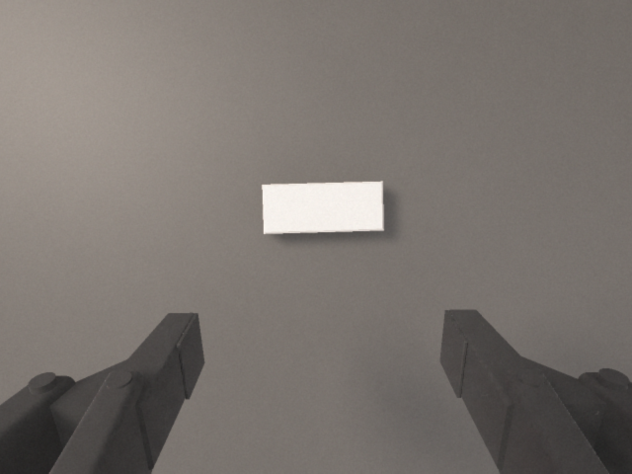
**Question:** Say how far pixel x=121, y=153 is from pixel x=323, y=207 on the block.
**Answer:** Around 112 millimetres.

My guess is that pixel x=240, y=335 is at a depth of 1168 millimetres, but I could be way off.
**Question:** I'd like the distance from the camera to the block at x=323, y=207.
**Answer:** I'd say 195 millimetres.

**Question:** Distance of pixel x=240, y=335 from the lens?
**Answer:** I'd estimate 212 millimetres.

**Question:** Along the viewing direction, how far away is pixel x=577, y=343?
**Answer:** Estimated at 219 millimetres.

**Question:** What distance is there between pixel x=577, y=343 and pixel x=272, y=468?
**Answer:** Somewhere around 183 millimetres.

